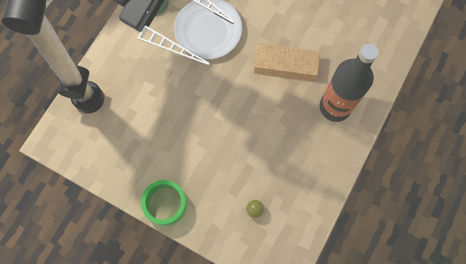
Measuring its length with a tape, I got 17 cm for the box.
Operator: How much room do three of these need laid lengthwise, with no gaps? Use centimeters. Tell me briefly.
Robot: That comes to 51 cm.
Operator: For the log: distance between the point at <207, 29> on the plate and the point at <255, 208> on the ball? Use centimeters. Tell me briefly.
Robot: I get 53.9 cm.
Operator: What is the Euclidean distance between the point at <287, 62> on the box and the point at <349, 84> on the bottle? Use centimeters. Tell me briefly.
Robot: It comes to 26.8 cm.
